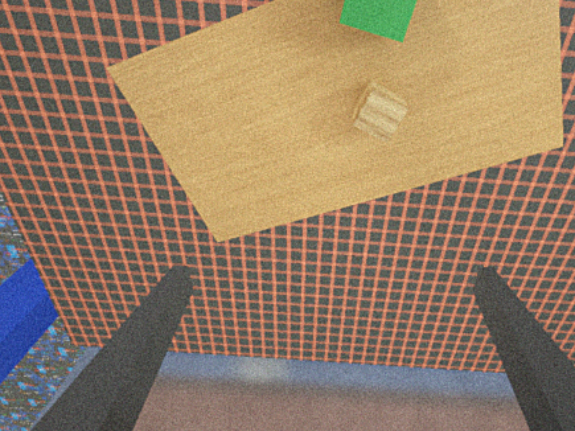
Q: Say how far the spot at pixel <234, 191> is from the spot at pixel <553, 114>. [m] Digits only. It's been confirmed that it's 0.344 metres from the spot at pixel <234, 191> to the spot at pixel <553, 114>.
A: 0.344
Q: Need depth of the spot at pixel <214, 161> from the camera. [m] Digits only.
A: 0.415
